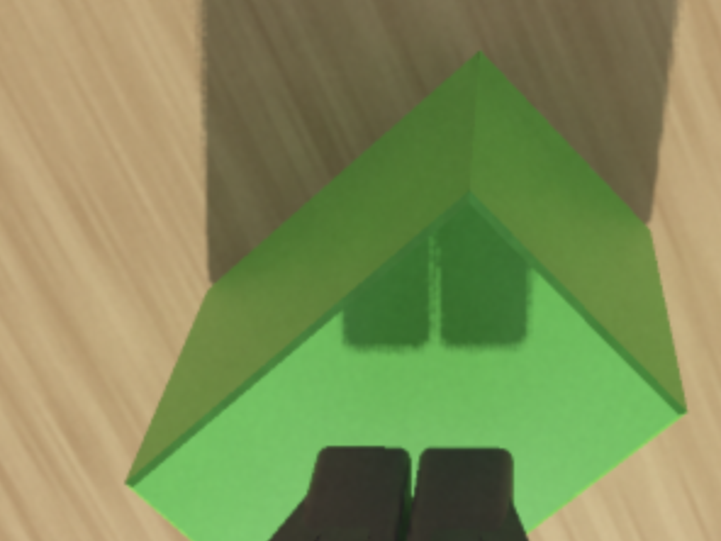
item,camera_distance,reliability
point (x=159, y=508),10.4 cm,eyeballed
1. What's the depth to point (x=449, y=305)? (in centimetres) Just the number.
13.3
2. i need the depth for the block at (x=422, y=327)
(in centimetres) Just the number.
13.5
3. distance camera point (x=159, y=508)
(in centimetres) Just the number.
14.5
